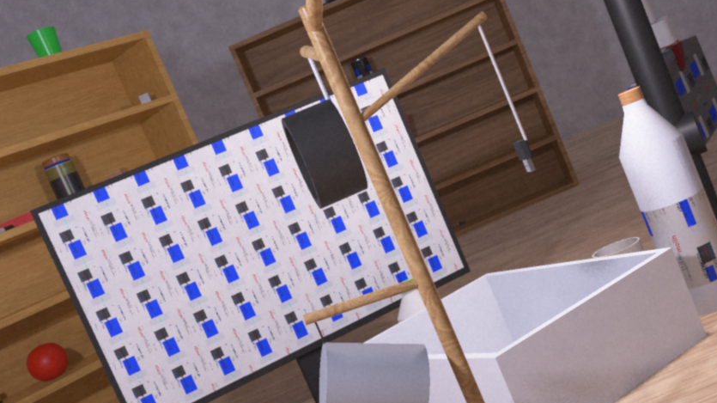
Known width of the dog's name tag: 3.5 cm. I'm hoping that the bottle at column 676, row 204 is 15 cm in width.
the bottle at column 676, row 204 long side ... 31.4 cm
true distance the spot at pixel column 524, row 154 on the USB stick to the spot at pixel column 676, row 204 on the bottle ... 47.7 cm
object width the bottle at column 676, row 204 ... 8.6 cm
